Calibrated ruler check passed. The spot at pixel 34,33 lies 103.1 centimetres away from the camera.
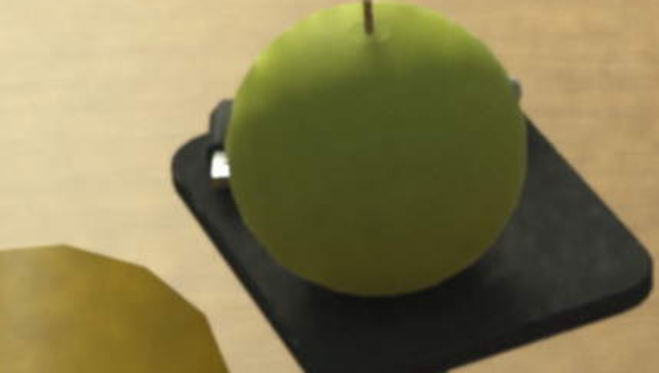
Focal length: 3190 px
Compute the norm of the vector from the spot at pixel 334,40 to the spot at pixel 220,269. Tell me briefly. It comes to 29.2 centimetres.
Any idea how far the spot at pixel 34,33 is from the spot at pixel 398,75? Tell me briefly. 41.8 centimetres
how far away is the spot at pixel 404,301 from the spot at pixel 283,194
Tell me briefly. Straight line: 4.3 centimetres.
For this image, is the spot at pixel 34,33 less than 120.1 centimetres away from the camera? Yep.
